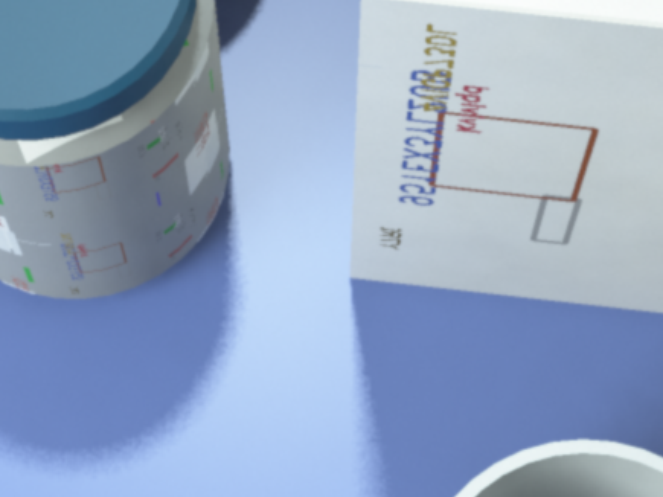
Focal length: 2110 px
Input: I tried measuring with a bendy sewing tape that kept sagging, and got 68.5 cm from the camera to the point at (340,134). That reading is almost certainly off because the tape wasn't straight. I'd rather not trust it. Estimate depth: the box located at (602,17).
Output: The z-distance from the camera to the box located at (602,17) is 41.1 cm.
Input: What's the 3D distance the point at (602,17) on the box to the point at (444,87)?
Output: A straight line from the point at (602,17) on the box to the point at (444,87) would be 4.9 cm long.
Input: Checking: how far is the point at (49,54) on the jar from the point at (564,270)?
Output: The Euclidean distance from the point at (49,54) on the jar to the point at (564,270) measures 15.6 cm.
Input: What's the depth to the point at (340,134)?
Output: The z-distance from the camera to the point at (340,134) is 58.8 cm.
